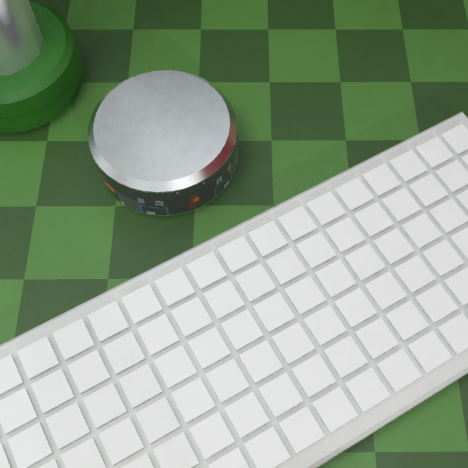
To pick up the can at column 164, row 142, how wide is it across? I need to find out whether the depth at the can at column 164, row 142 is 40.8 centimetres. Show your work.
Depth ≈ 35.6 cm
Edge pixels: (88, 142), (237, 142)
Span in the image = 237 - 88 = 149 px
Focal length ≈ 640 px
Real span = depth * span in the image / focal length = 35.6 * 149 / 640 = 8.3 cm
